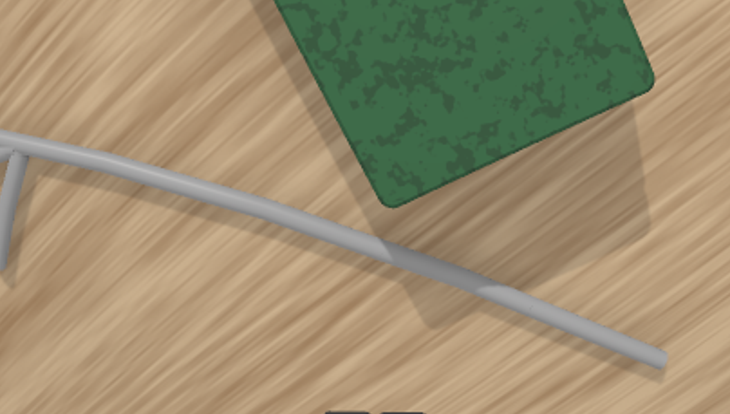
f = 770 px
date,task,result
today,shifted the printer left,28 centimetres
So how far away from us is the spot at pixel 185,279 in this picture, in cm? 19.6 centimetres, roughly.
